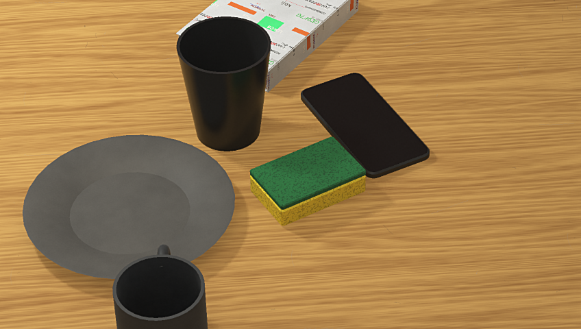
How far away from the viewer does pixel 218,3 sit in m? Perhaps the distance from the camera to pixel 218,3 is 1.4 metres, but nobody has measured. Looks like 1.77 metres.
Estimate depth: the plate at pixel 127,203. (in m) 1.57 metres or so.
